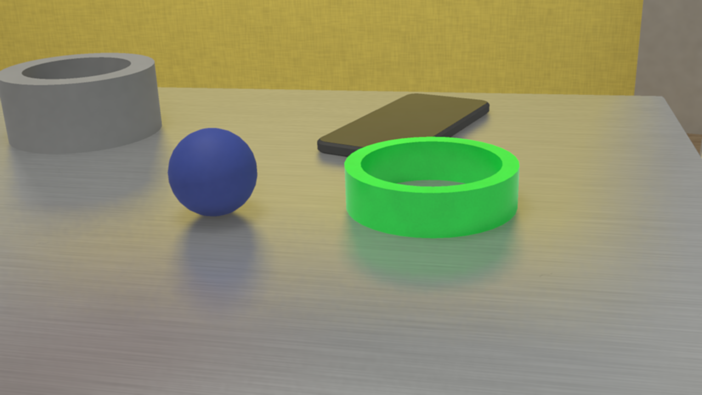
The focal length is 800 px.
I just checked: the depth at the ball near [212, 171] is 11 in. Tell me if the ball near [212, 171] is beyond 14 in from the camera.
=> no
